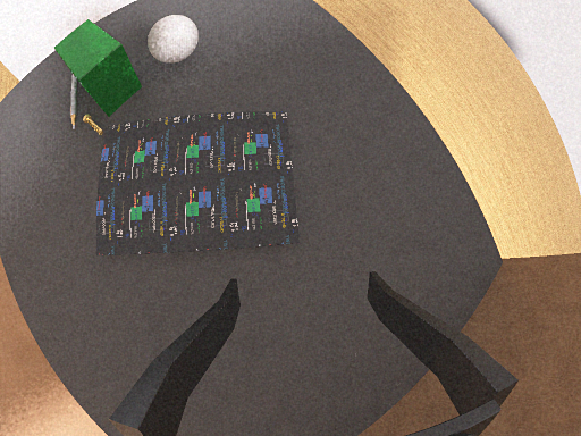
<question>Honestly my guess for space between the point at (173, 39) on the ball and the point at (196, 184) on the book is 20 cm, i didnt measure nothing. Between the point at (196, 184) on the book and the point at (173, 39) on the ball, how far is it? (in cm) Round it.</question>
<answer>18 cm</answer>
